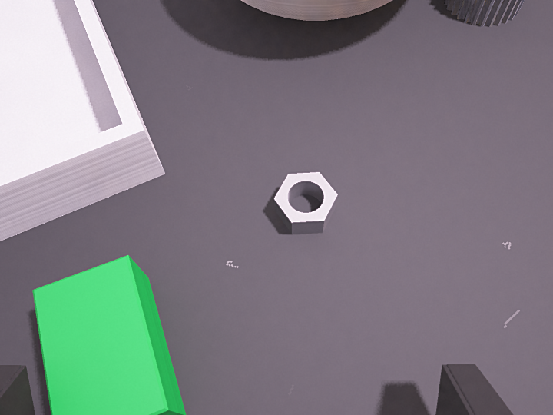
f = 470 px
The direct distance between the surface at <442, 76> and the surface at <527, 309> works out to 10.1 cm.
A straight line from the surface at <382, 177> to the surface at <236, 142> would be 5.9 cm long.
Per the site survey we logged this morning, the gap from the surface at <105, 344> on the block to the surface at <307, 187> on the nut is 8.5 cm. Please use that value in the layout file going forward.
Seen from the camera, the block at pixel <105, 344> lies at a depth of 13.2 cm.
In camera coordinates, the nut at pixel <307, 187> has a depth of 17.3 cm.
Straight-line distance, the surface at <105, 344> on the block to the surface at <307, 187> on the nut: 8.5 cm.
